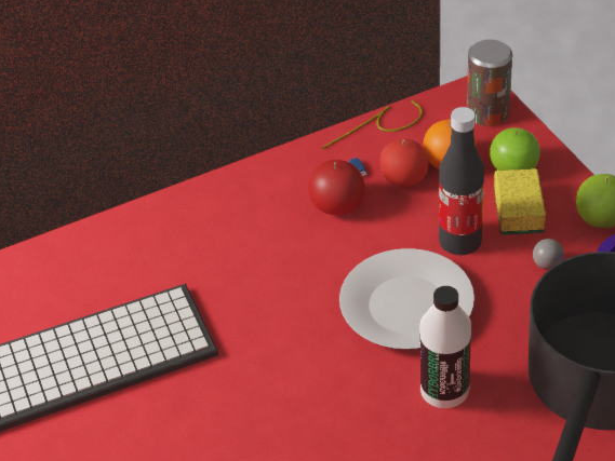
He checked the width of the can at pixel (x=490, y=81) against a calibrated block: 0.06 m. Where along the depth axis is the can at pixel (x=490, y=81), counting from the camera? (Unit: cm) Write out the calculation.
Actual size ≈ 6.0 cm (given)
Opposite edges: (467, 81), (510, 83)
Size in pixels = √((510 − 467)² + (83 − 81)²) = 43 px
Focal length ≈ 1430 px
Distance from the camera = focal length × actual size / size in pixels = 1430 × 6.0 / 43 = 199.5 cm
